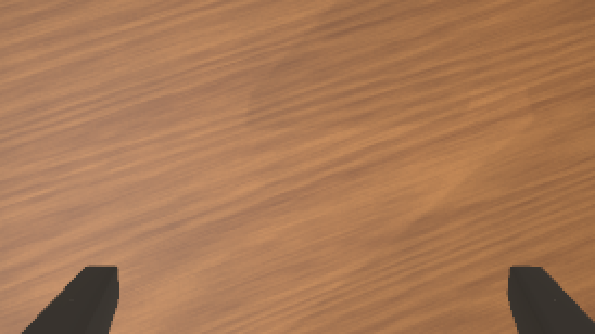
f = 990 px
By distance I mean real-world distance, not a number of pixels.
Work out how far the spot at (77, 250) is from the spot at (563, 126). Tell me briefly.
Close to 11.5 cm.
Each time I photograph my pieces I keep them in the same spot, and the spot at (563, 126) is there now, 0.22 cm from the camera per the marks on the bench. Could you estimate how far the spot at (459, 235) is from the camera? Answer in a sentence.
I'd estimate 22.7 cm.
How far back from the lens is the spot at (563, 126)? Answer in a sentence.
Roughly 23.2 cm. The 0.22 cm figure must have the wrong number or unit.
